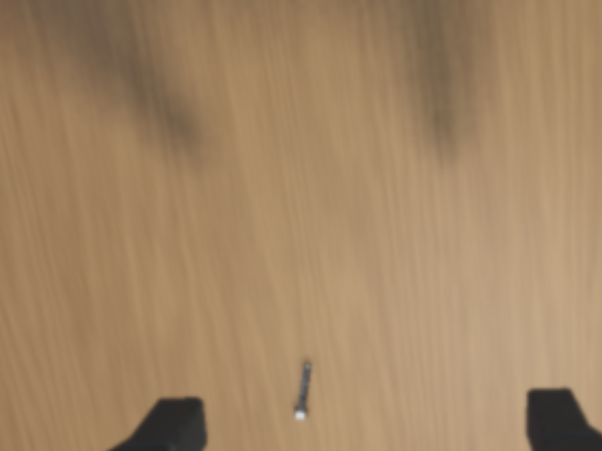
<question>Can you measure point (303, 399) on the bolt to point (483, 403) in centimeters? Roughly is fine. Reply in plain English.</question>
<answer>Straight line: 6 cm.</answer>
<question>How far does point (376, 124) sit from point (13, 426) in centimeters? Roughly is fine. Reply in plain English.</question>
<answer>Just about 17 cm.</answer>
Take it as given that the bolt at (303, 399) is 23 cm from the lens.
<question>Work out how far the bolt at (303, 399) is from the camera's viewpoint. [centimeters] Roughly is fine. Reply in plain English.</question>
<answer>According to the information above, 23 cm.</answer>
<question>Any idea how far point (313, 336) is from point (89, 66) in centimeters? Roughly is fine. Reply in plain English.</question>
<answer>Straight line: 11 cm.</answer>
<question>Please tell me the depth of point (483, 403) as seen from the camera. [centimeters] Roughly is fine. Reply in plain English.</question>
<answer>The depth is 22 cm.</answer>
